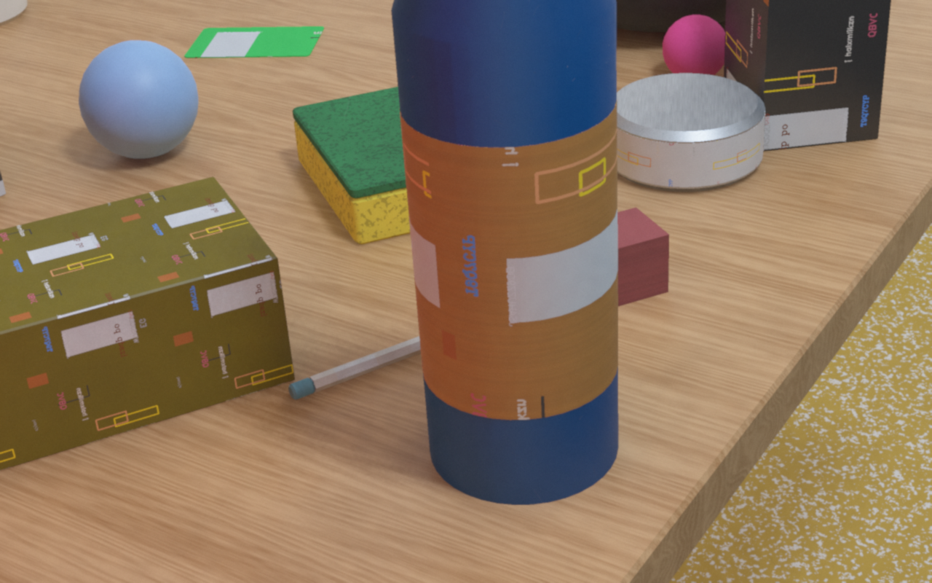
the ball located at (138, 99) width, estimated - 6.5 centimetres
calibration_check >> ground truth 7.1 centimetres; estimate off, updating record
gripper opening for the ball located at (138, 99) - 7.1 centimetres
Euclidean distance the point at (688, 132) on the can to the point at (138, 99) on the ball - 32.6 centimetres
